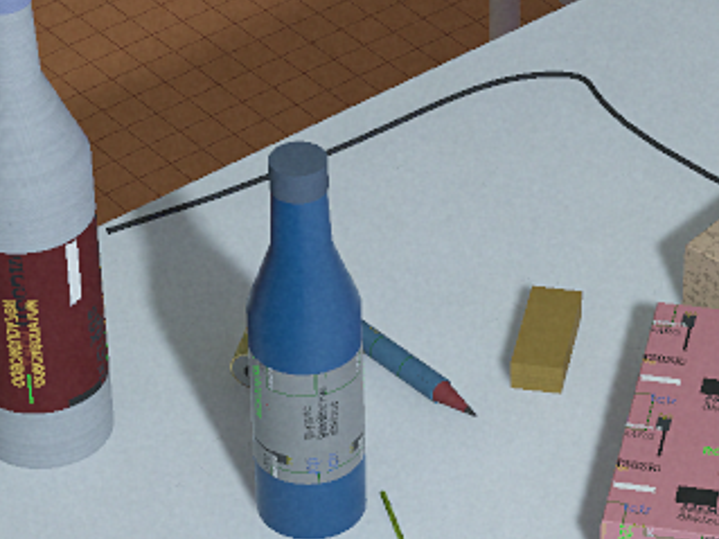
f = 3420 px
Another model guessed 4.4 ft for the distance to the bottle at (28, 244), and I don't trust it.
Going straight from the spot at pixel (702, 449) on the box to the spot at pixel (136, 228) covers 1.3 ft.
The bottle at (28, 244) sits 5.9 ft from the camera.
